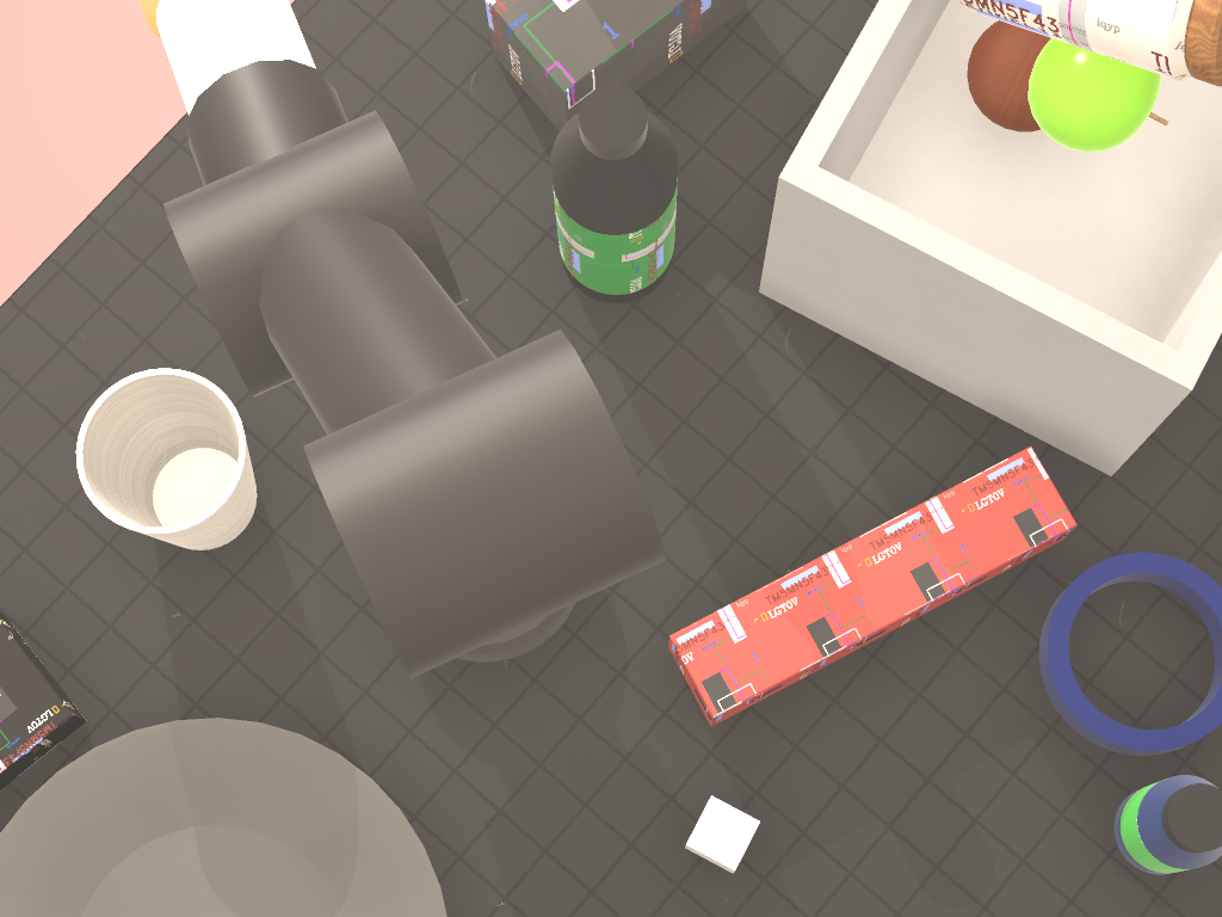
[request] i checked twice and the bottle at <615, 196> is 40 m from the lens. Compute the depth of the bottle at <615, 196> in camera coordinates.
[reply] It looks closer to 40.2 inches, so I'd double-check that 40 m.
